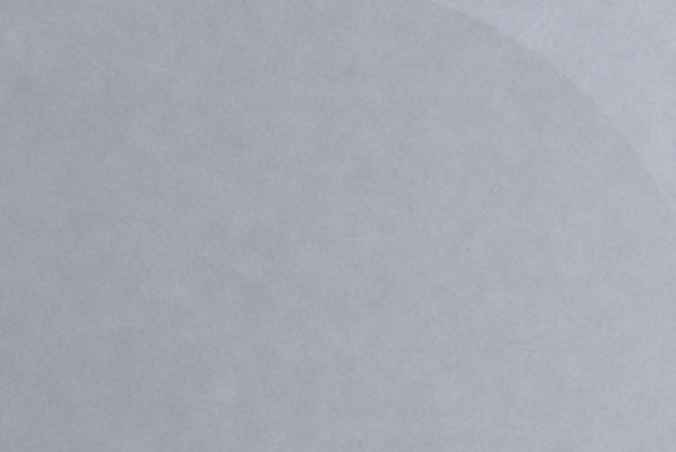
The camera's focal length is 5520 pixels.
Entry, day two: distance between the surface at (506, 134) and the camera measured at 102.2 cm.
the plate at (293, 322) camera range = 100.9 cm.
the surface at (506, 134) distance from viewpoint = 102.2 cm.
